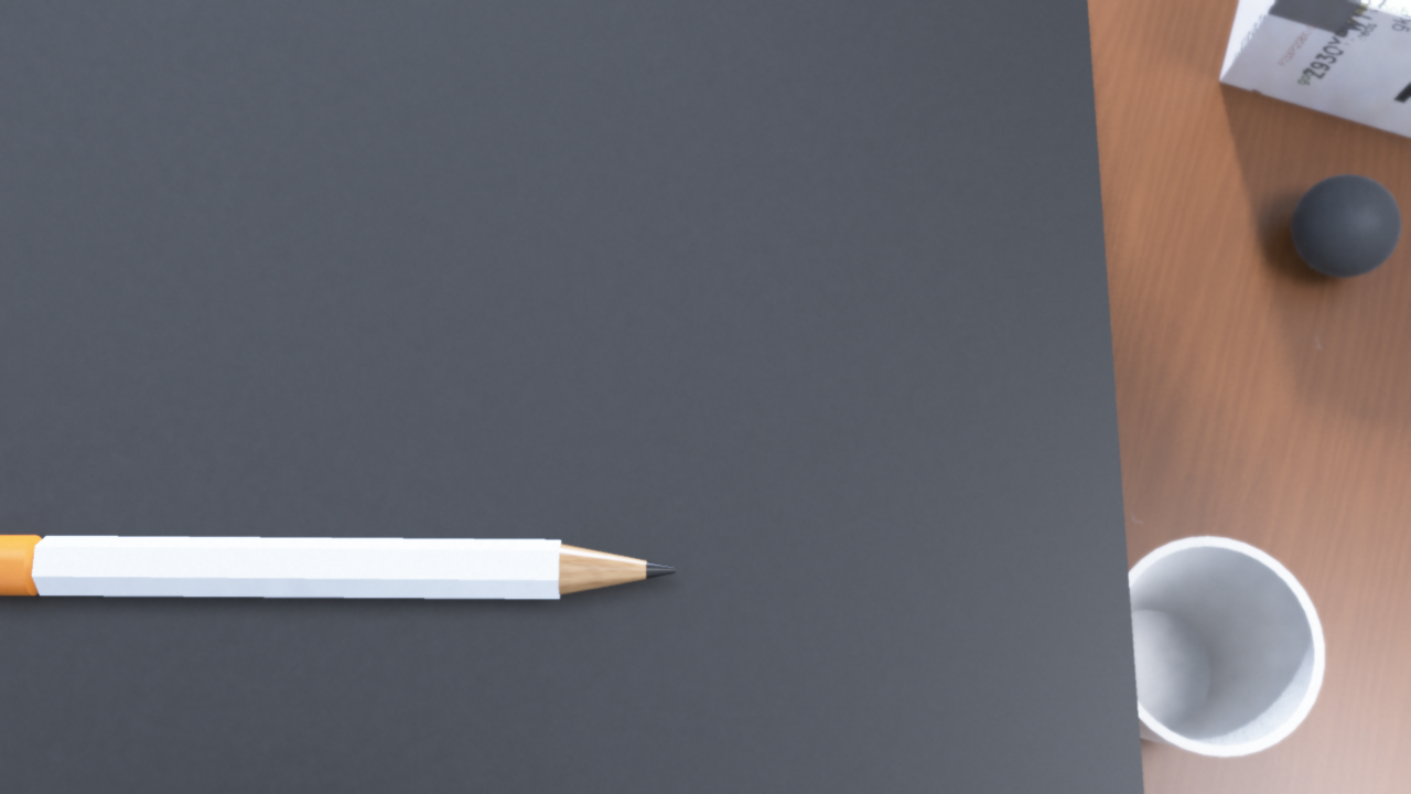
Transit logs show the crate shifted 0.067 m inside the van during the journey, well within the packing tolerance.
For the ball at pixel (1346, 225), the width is 0.039 m.
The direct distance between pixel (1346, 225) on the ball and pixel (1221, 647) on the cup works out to 0.166 m.
